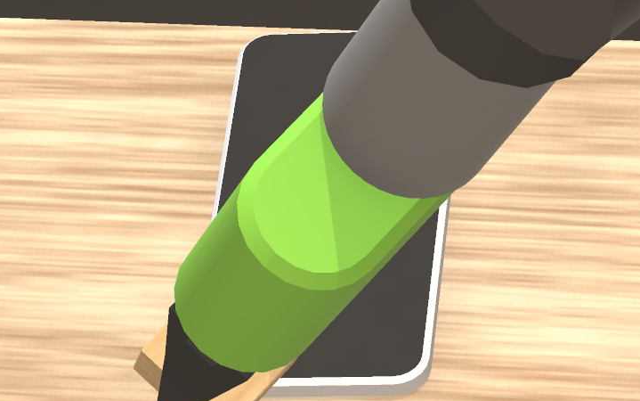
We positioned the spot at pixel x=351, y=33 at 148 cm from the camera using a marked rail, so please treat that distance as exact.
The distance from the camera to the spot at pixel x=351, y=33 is 148 cm.
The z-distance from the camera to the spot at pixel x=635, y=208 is 141.8 cm.
